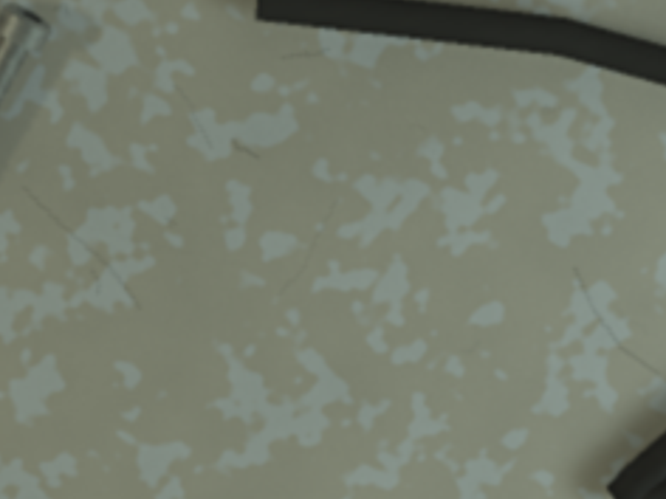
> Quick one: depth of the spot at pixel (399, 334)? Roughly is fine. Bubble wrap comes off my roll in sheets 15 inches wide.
9 inches
